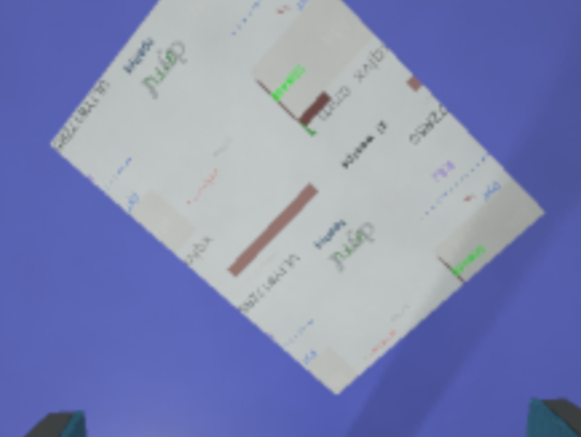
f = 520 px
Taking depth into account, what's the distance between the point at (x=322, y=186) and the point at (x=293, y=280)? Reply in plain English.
They're about 7.5cm apart.
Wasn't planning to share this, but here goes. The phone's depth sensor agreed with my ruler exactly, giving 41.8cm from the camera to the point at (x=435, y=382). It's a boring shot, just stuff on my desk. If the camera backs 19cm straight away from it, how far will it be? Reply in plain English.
It works out to 60.8cm.
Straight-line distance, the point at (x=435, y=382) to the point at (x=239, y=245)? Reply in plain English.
19.3cm
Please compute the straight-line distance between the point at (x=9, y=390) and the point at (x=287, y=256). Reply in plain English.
26.8cm
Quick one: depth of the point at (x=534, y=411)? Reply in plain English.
9.7cm from the camera.
